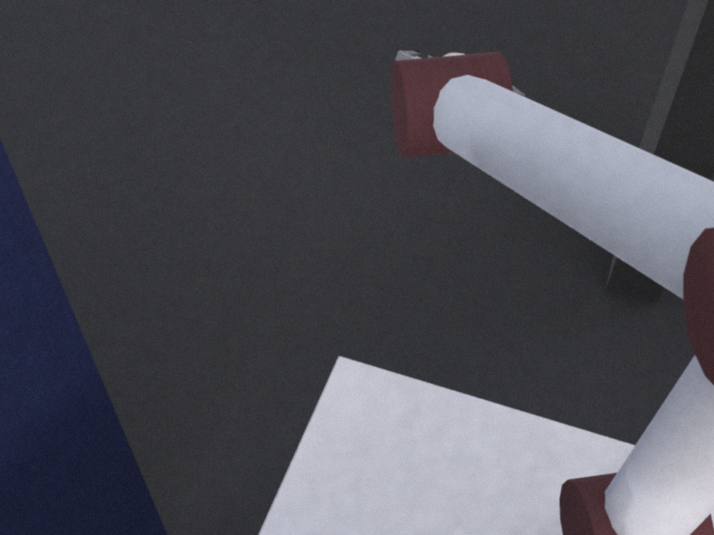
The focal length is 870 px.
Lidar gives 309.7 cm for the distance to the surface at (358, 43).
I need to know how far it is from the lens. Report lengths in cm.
309.7

